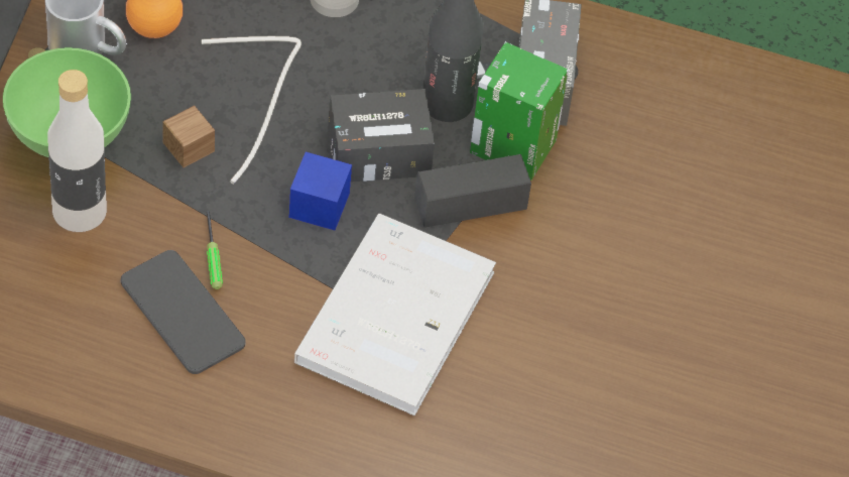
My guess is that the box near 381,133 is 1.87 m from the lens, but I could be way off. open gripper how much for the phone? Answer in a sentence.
For the phone, the width is 0.07 m.
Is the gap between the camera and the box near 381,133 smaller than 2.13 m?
no
